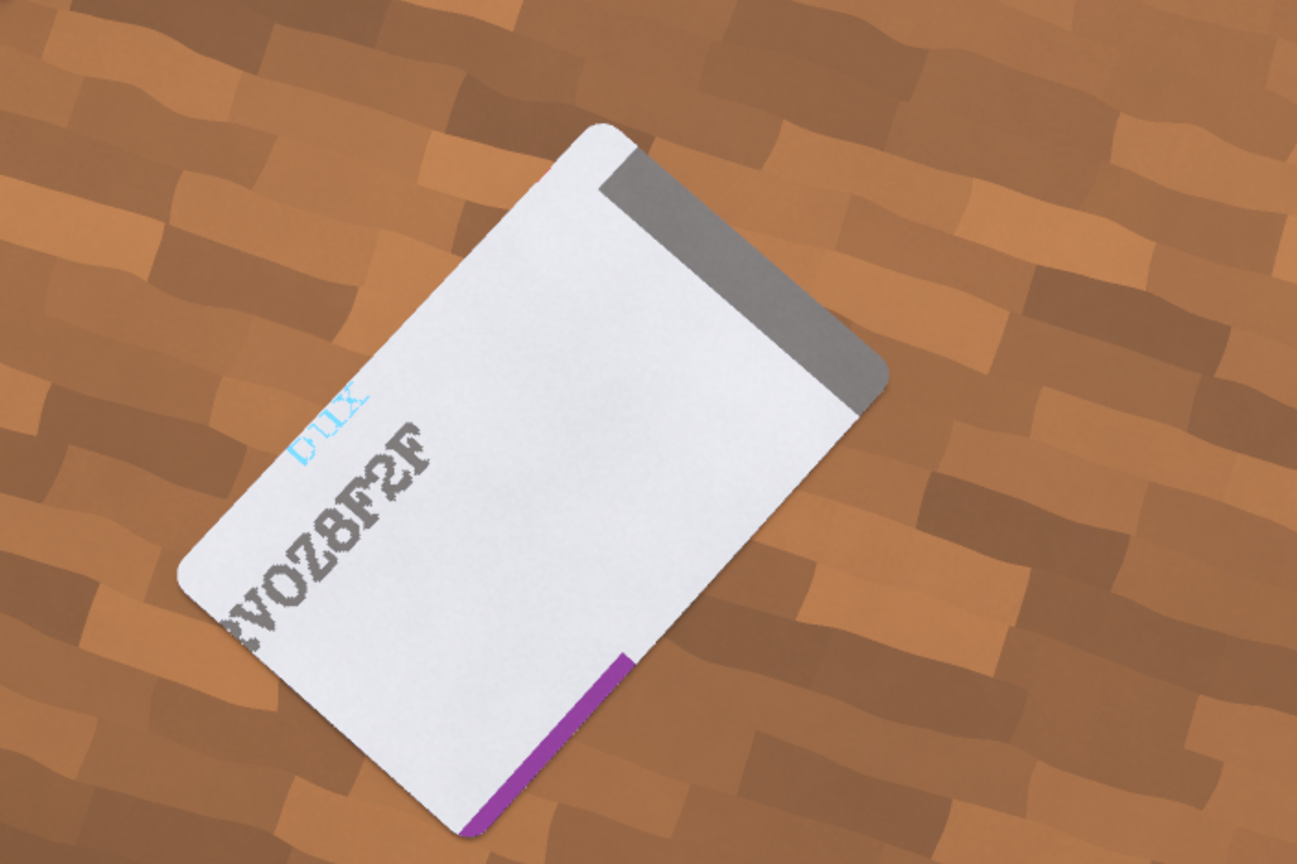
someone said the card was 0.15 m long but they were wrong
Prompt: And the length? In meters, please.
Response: Approximately 0.09 m.

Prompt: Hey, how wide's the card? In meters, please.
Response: Approximately 0.05 m.

